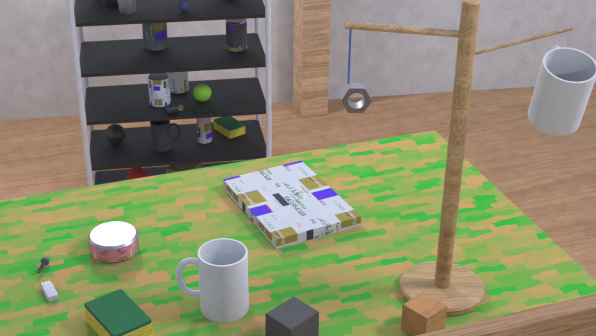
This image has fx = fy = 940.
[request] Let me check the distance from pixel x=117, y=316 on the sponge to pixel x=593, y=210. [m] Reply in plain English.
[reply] Around 2.44 m, point to point.
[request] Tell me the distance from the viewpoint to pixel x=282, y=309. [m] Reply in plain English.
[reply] Estimated at 1.4 m.
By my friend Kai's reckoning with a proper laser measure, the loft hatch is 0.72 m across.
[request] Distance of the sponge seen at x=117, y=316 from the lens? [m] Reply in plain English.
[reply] The camera is 1.41 m from the sponge seen at x=117, y=316.
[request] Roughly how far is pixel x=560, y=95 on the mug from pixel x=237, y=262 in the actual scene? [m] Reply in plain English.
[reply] It comes to 0.53 m.
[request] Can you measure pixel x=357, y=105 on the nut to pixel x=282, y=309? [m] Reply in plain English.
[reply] ~0.32 m
